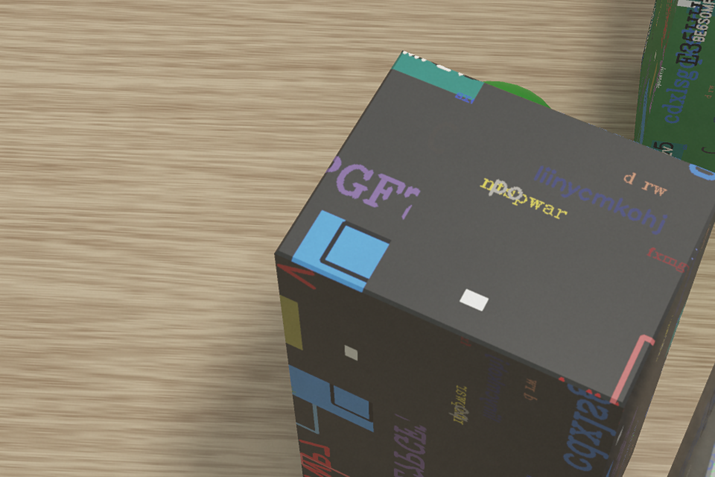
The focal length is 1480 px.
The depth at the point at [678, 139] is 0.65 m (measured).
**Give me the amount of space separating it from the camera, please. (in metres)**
0.65 m

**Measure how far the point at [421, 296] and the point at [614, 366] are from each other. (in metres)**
approximately 0.059 m

